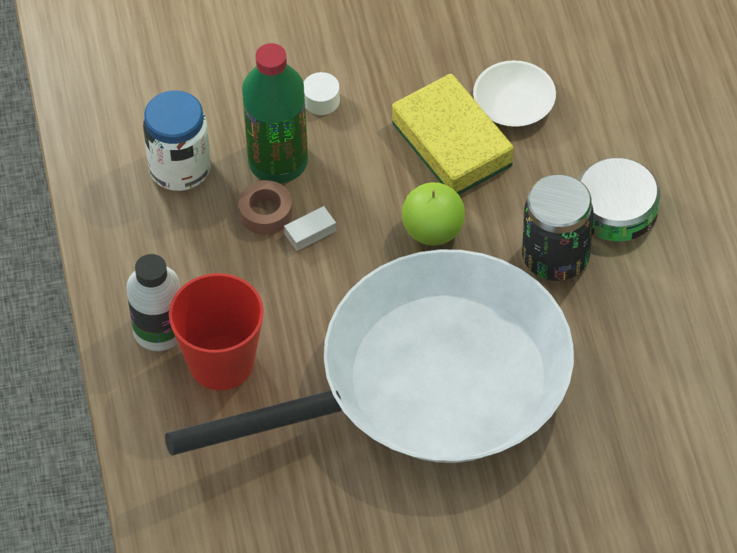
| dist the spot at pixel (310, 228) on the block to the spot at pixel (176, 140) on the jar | 0.16 m |
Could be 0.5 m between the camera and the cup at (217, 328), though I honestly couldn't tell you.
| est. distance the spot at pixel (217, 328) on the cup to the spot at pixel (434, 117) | 0.32 m |
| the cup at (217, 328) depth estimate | 2.81 m |
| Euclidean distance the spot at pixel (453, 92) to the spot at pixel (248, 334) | 0.35 m |
